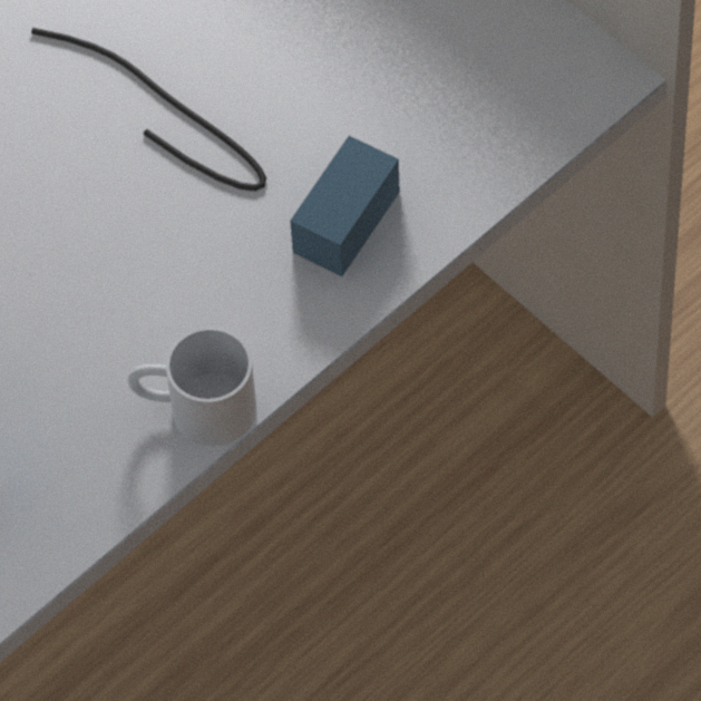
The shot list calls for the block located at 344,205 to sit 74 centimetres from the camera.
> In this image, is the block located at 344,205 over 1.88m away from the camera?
Yes.
